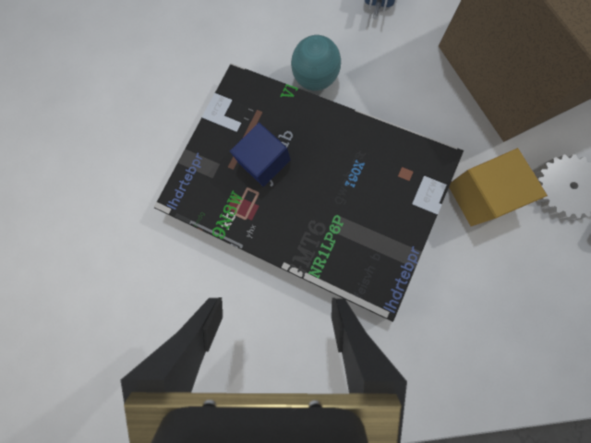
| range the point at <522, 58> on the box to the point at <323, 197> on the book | 163 mm |
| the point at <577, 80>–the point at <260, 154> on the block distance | 199 mm |
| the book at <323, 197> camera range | 244 mm |
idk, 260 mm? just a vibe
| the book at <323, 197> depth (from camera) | 244 mm |
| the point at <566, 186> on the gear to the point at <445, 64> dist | 142 mm |
